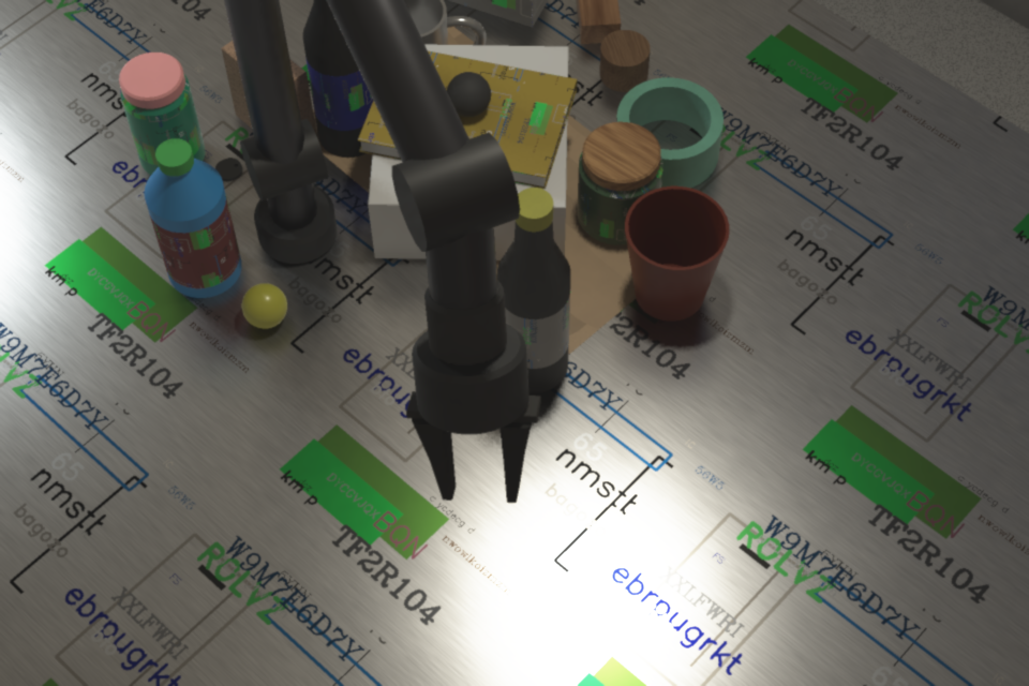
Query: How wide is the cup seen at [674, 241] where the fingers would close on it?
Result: Roughly 0.09 m.
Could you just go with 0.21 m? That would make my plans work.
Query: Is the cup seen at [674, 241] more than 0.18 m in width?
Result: Nope.
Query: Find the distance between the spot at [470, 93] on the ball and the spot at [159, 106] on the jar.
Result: Roughly 0.28 m.
